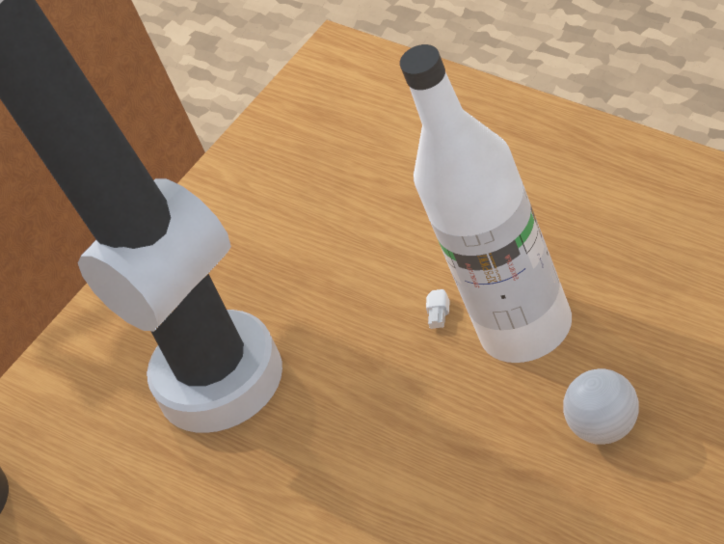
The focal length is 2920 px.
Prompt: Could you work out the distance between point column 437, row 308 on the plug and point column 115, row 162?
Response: 0.31m

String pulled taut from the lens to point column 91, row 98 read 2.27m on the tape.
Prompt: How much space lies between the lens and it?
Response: 2.27m

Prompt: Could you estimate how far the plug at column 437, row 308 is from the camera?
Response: 2.46m

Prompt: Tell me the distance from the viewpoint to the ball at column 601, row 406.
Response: 2.28m

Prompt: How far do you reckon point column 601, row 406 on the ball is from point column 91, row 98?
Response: 0.46m

